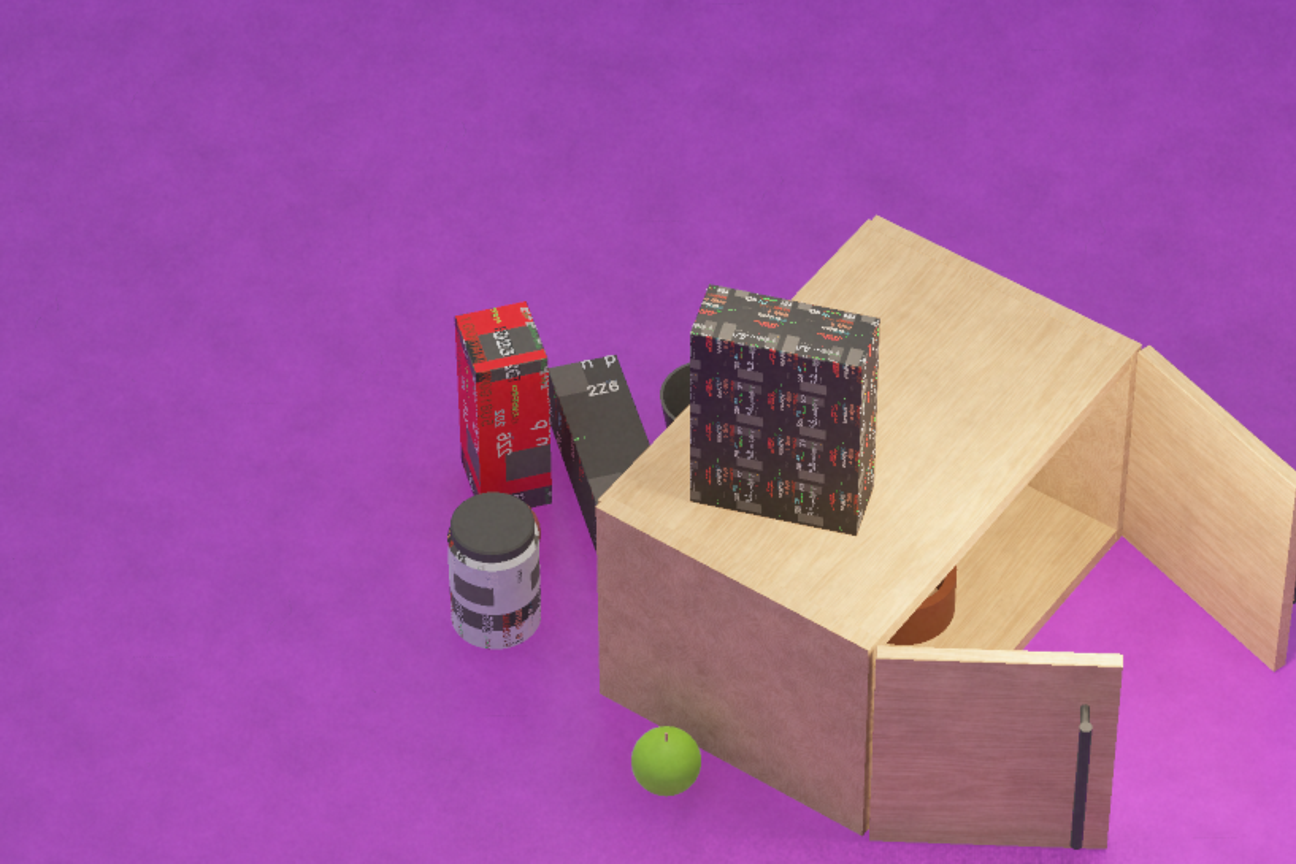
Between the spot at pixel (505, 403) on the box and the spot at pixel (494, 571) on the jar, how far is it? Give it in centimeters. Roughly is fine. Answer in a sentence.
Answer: In the real scene, the spot at pixel (494, 571) on the jar and the spot at pixel (505, 403) on the box are separated by 17 cm, point to point.
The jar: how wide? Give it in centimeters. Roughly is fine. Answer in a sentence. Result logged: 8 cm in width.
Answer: The span of the jar from edge to edge is 8 cm.
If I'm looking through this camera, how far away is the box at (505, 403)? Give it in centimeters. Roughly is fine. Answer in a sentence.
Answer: The z-distance from the camera to the box at (505, 403) is 485 cm.
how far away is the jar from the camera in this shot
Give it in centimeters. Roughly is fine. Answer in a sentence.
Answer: The distance between the lens and the jar is 476 cm.
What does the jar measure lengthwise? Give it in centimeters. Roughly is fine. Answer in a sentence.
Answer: The span of the jar along its longest direction is 15 cm.
